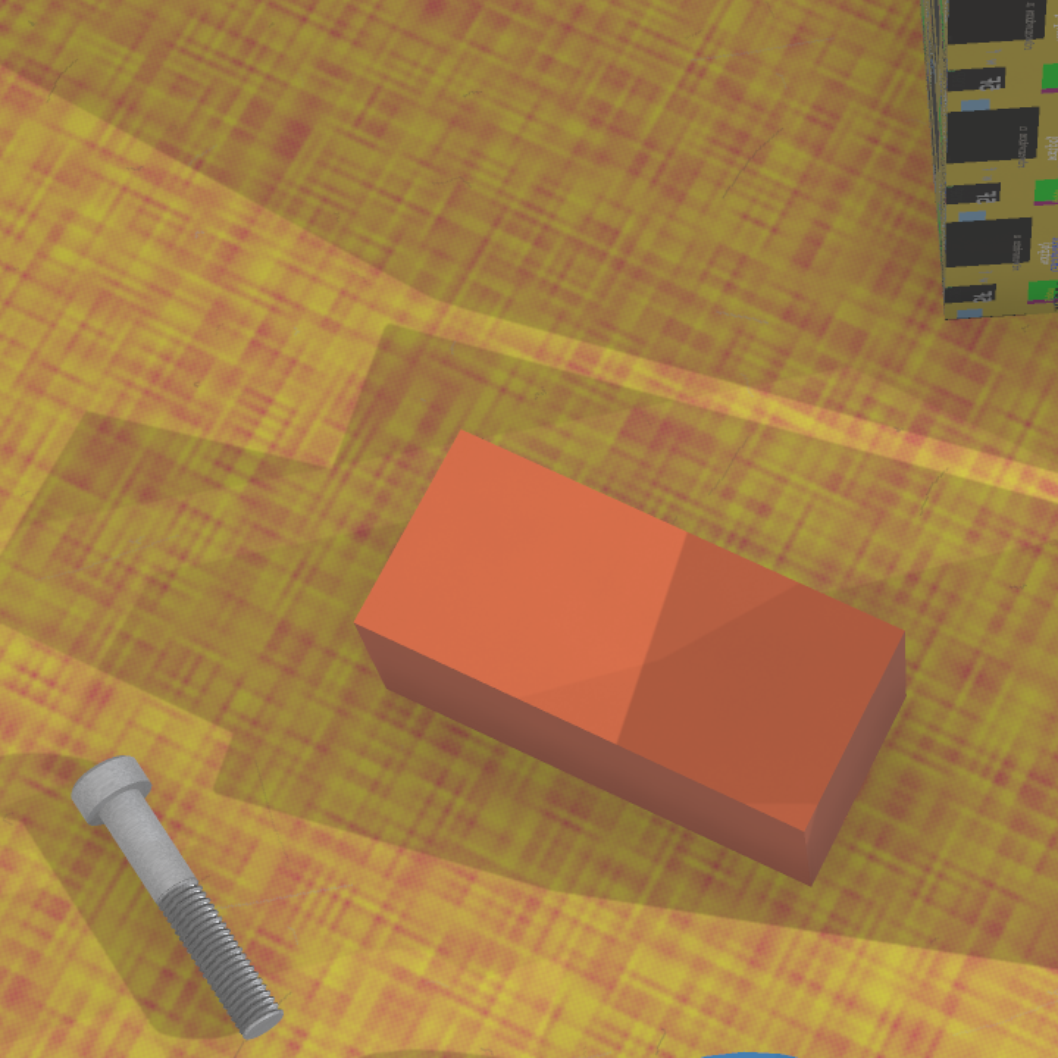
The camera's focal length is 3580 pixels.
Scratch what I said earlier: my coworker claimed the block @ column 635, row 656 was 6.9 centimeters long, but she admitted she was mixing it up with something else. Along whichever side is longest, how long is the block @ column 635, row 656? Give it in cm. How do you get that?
Depth ~ 88.9 cm
Opposite edges: (397, 543), (871, 765)
Span in the image = sqrt((871 - 397)**2 + (765 - 543)**2) = 523 px
True span = depth * span in the image / focal length = 88.9 * 523 / 3580 = 13.0 cm
